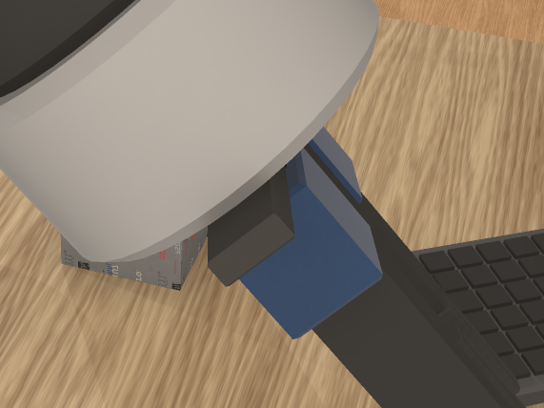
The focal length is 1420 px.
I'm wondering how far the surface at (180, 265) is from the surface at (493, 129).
289 mm
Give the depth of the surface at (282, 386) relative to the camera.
777 mm
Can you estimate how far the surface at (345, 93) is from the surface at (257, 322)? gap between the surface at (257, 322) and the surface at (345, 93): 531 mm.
531 mm
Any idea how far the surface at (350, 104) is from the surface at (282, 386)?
283 mm
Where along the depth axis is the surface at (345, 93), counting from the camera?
251 mm
